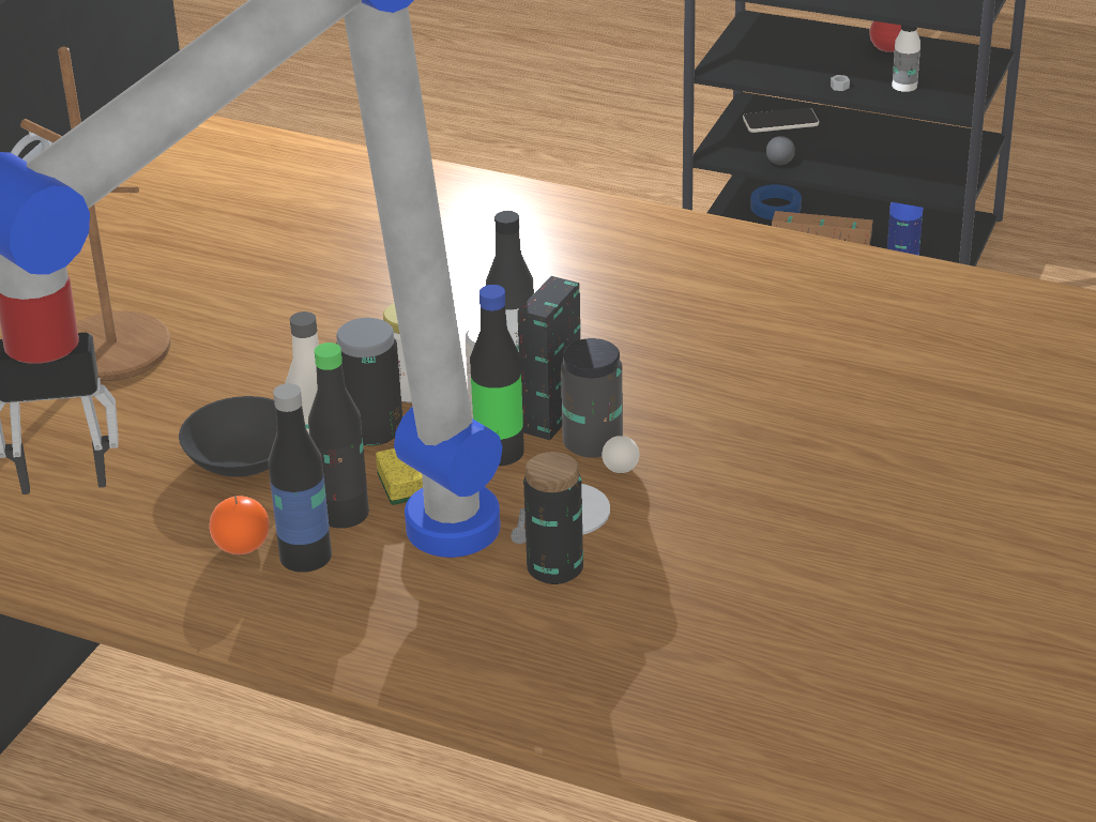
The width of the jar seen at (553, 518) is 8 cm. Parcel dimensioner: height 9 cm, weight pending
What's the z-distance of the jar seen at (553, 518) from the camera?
approximately 321 cm

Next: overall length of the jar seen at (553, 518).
approximately 20 cm

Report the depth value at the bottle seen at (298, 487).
approximately 324 cm

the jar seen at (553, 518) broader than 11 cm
no

